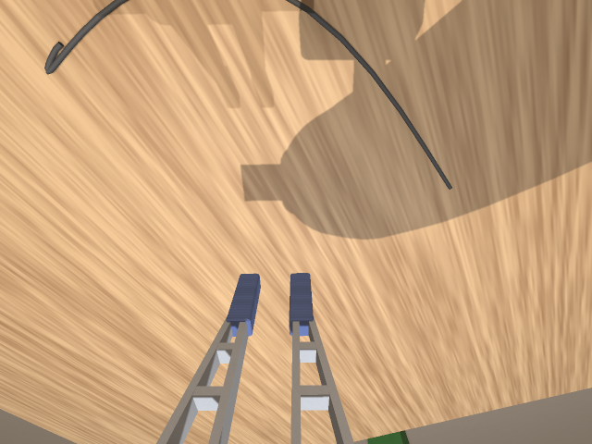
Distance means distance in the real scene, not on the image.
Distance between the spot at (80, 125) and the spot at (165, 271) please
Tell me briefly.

Close to 14.3 centimeters.

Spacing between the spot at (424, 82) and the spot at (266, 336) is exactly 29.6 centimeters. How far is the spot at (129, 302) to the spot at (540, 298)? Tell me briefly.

Straight line: 45.3 centimeters.

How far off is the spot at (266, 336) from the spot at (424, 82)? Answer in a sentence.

I get 29.6 centimeters.

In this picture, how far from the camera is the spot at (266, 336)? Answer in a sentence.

The camera is 29.7 centimeters from the spot at (266, 336).

